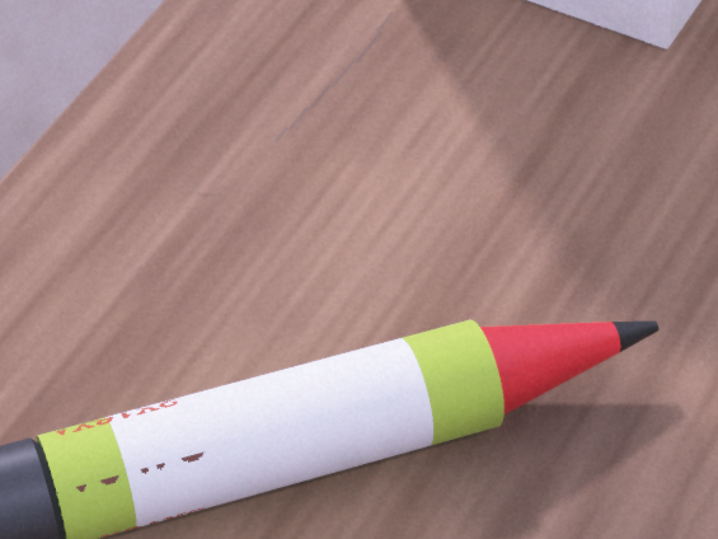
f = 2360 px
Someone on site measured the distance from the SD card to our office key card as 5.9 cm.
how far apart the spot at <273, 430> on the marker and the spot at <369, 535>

2 cm

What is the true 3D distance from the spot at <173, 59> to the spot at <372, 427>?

9.4 cm

